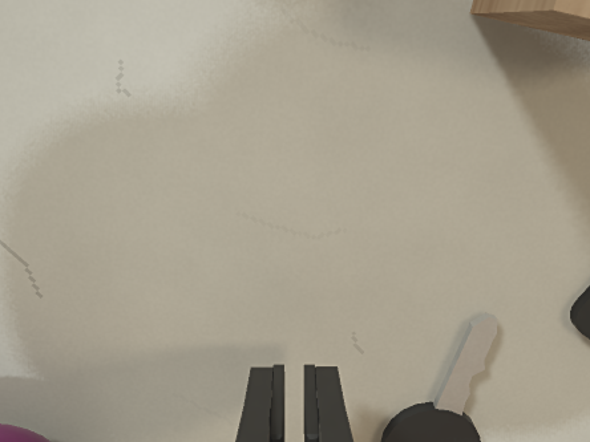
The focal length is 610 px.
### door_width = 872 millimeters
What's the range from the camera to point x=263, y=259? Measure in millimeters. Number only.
121

